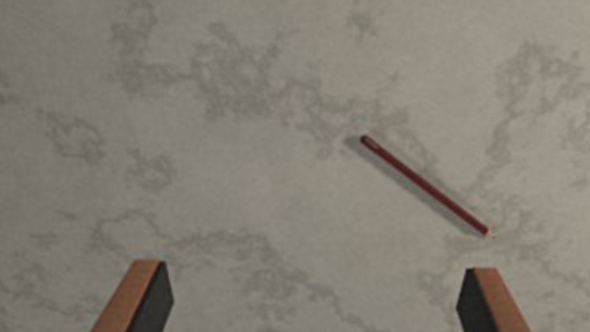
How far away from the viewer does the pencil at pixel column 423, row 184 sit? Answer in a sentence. It's roughly 0.31 meters from the lens.
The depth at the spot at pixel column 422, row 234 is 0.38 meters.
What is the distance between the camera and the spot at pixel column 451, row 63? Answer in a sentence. That's 0.3 meters.
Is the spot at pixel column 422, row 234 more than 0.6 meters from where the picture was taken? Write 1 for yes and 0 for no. 0
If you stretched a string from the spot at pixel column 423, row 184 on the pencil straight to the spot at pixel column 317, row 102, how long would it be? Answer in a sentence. I get 0.11 meters.
